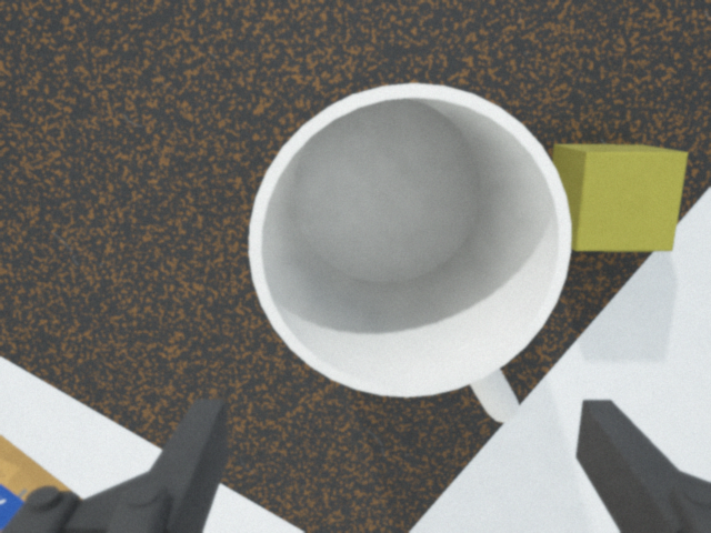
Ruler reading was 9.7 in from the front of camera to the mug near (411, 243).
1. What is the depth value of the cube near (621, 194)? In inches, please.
8.3
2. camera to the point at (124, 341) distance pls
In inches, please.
10.3
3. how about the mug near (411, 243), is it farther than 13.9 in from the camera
No
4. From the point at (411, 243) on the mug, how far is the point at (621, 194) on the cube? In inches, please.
3.2
